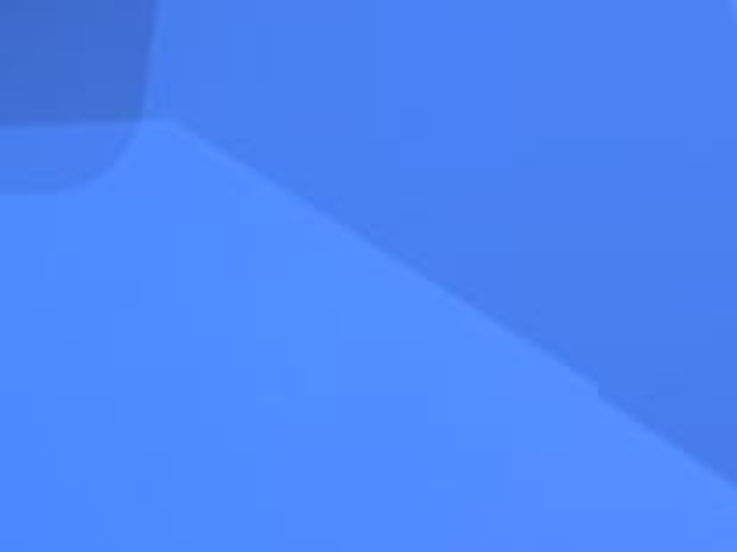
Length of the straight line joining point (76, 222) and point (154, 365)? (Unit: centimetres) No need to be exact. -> ~1 centimeter
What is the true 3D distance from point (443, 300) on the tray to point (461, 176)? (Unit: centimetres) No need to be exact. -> ~1 centimeter
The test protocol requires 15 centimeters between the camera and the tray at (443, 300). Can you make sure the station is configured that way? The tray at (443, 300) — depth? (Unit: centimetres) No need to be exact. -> ~10 centimeters
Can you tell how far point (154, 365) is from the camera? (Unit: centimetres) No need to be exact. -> ~10 centimeters
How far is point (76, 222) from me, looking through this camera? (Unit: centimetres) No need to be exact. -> ~10 centimeters
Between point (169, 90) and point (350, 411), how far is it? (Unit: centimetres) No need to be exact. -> ~3 centimeters
